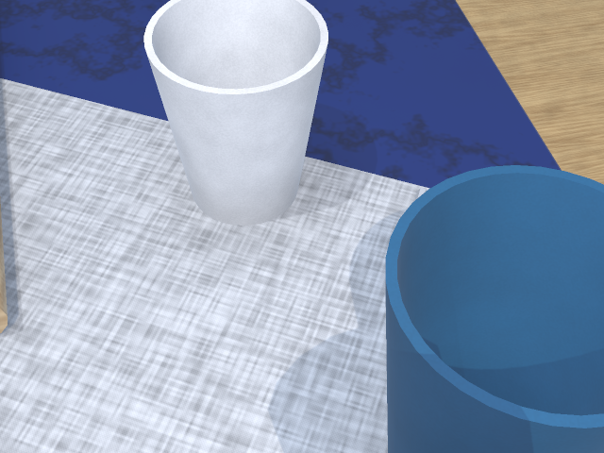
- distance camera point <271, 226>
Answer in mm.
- around 356 millimeters
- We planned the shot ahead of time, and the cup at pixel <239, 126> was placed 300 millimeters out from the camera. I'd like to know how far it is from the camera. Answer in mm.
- 300 millimeters
